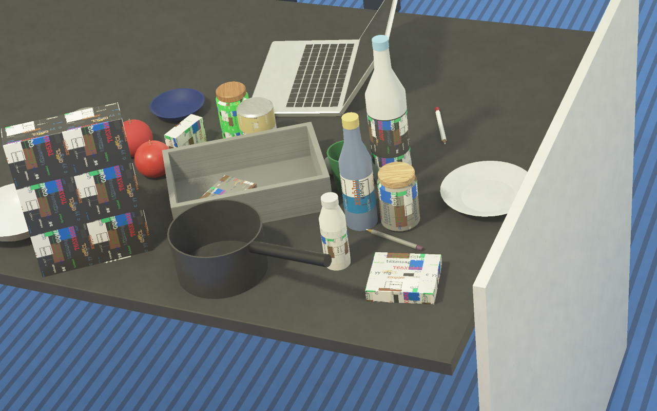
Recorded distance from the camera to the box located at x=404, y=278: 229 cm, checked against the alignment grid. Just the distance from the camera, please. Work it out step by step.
Depth = 229.0 cm (given)
So the depth is 229.0 cm.
